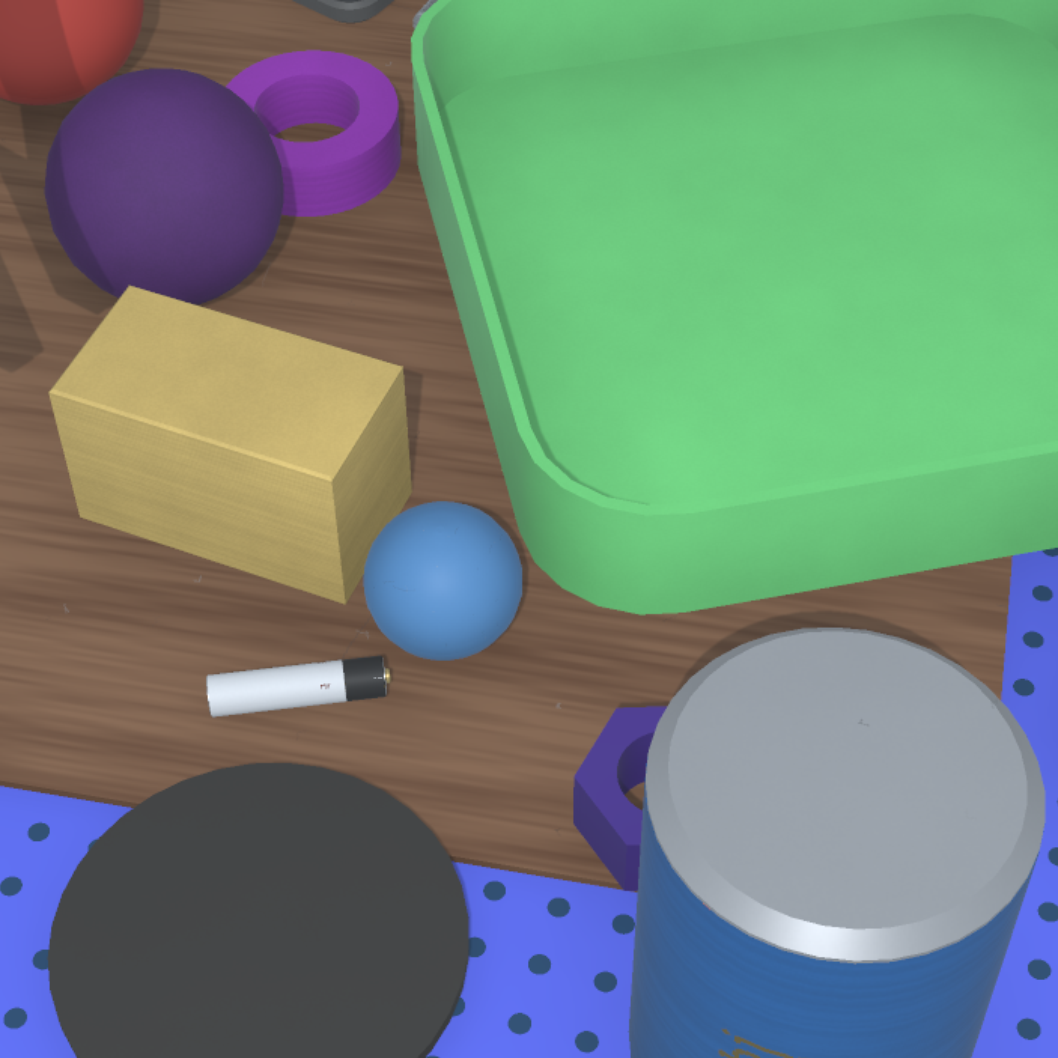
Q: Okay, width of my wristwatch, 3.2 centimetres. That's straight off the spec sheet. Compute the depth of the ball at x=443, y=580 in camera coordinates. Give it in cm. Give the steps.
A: Actual span: about 3.8 cm
Opposite edges: (386, 525), (497, 635)
Span in the image = sqrt((497 - 386)^2 + (635 - 525)^2) = 156 px
Focal length: about 2210 px
Depth = focal length * actual span / span in the image = 2210 * 3.8 / 156 = 53.8 cm
